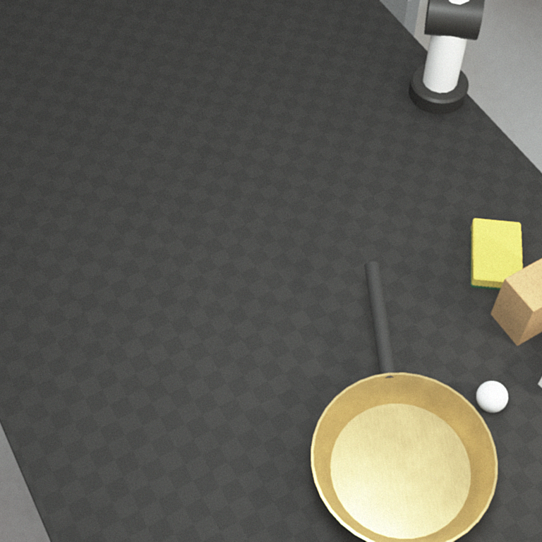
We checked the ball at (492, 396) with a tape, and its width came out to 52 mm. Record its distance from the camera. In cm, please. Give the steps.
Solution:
True size ≈ 5.2 cm, as given
Edge pixels: (476, 396), (507, 396)
Apparent size = 507 - 476 = 31 px
Focal length ≈ 860 px
Distance from the camera = focal length * true size / apparent size = 860 * 5.2 / 31 = 144.3 cm
